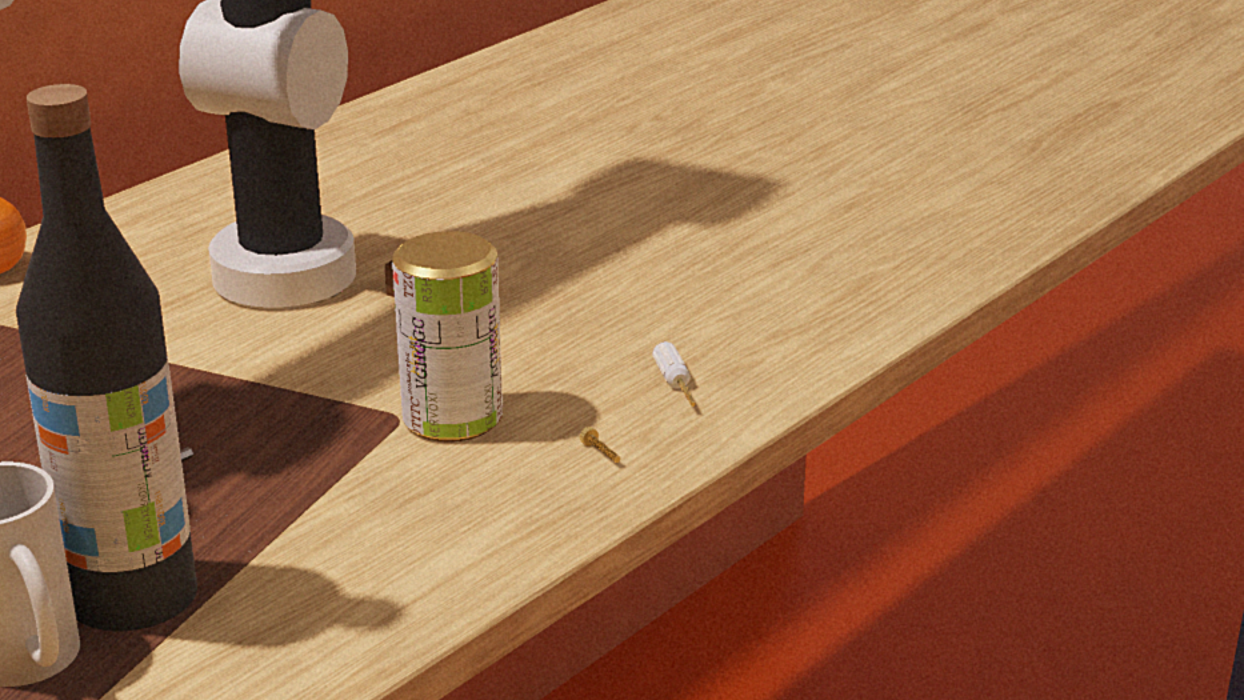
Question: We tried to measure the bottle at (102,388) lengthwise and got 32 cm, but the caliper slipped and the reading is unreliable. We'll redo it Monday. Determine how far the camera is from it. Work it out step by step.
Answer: Actual size ≈ 30.6 cm
Endpoints: (58, 84), (131, 630)
Apparent size = √((131 - 58)² + (630 - 84)²) = 551 px
Focal length ≈ 2010 px
Distance = focal length · actual size / apparent size = 2010 · 30.6 / 551 = 111.6 cm
